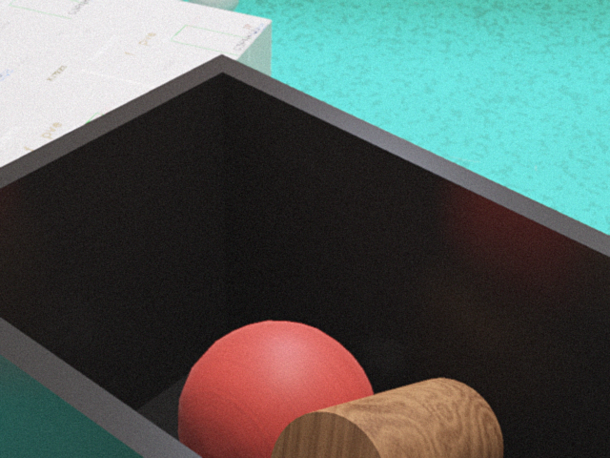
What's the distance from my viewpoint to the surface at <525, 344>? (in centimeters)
54.4
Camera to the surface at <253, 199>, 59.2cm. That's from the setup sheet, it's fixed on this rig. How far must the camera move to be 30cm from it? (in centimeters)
29.2
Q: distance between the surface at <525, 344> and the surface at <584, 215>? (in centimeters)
26.5
